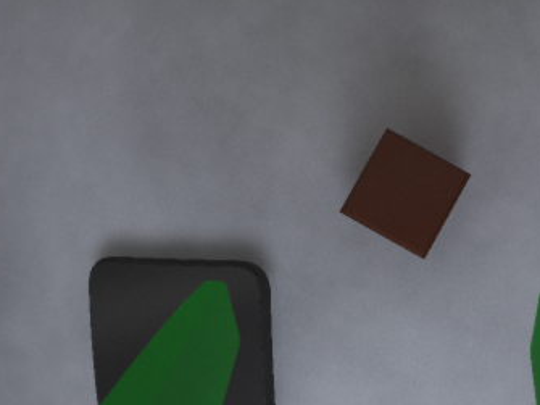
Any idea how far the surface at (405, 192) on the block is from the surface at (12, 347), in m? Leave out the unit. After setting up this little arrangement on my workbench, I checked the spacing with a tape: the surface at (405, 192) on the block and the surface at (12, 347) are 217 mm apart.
0.217
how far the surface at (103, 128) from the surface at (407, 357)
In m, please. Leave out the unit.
0.172
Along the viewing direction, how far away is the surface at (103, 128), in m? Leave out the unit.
0.261
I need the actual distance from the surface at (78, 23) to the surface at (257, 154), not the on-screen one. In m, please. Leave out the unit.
0.121
